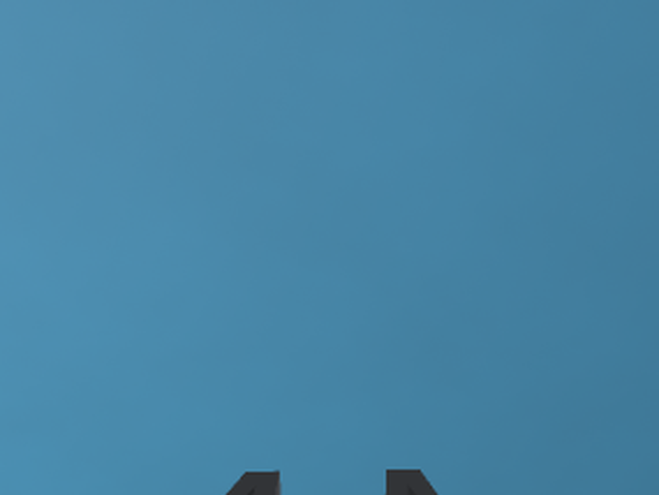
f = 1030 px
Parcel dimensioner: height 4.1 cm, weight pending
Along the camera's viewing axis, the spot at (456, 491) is 42.7 cm out.
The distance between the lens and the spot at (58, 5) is 29.1 cm.
